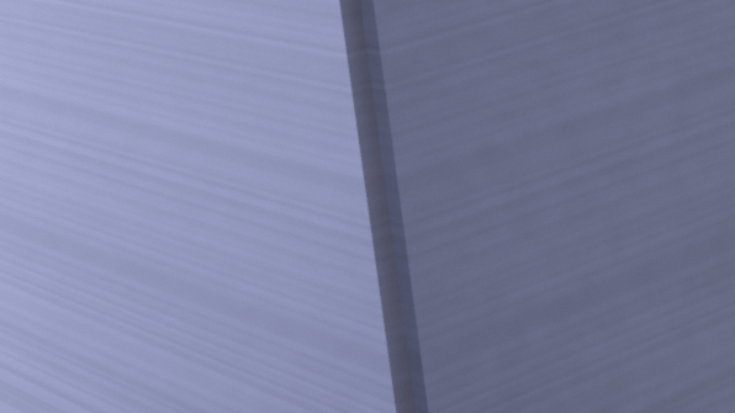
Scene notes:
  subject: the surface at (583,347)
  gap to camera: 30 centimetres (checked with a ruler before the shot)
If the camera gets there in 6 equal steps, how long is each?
Going by the figure you gave, it's 5 centimetres.
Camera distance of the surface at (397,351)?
28.5 centimetres from the camera.
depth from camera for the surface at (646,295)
That's 30.6 centimetres.
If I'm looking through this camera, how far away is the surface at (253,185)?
30.1 centimetres from the camera.
